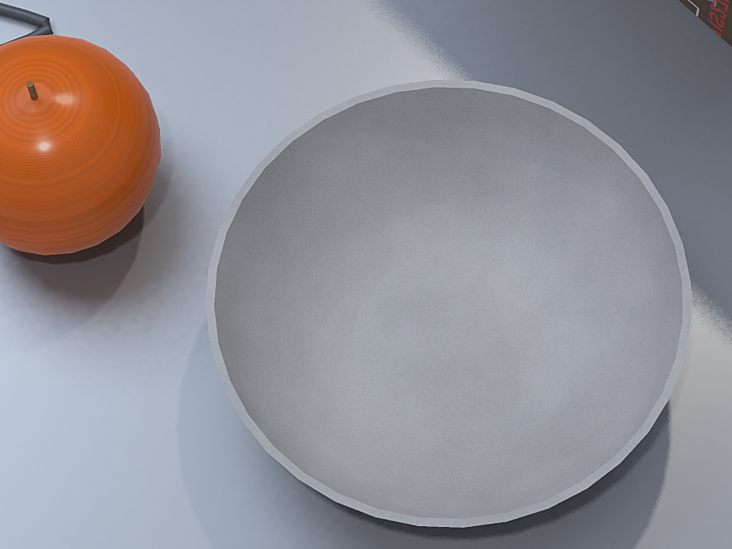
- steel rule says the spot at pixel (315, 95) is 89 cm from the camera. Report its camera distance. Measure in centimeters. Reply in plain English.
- Measured from the camera, the spot at pixel (315, 95) is 89 cm away.
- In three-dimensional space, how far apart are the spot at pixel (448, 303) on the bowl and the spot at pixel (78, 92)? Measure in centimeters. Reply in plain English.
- The direct distance between the spot at pixel (448, 303) on the bowl and the spot at pixel (78, 92) works out to 16 cm.
